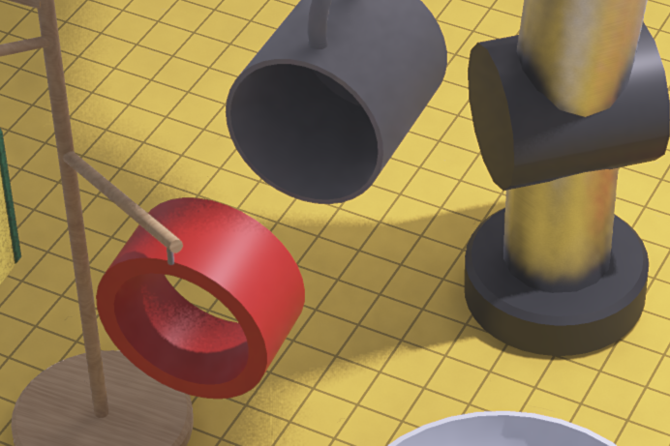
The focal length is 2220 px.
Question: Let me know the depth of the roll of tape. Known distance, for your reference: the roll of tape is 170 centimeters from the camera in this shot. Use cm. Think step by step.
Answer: Distance ~ 170.0 cm (as stated)
So the depth is 170.0 cm.
